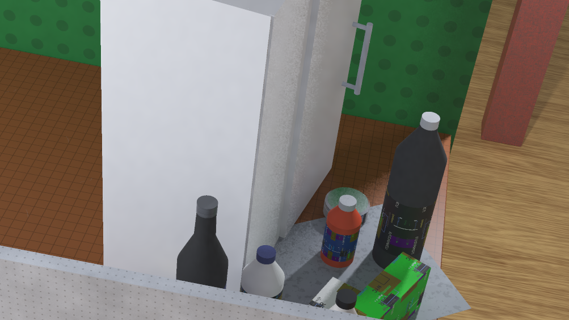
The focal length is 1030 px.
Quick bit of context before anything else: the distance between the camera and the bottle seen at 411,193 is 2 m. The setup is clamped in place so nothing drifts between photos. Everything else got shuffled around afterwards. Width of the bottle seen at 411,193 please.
0.1 m
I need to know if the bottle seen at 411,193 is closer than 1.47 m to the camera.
nope
